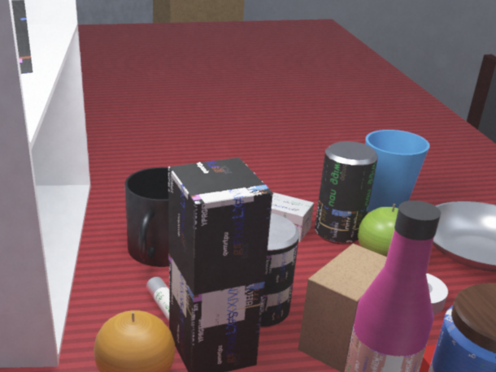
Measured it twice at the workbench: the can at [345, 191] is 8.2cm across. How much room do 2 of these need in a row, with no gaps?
16.4cm
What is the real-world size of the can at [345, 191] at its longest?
16.7cm
